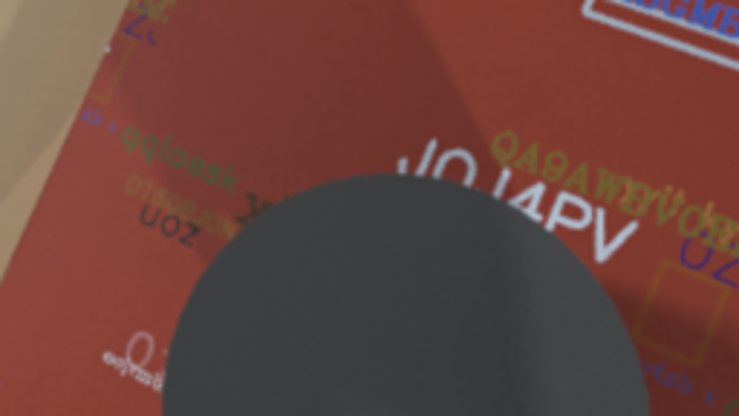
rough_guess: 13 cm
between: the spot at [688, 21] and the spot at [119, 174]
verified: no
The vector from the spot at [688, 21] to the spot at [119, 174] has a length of 10 cm.
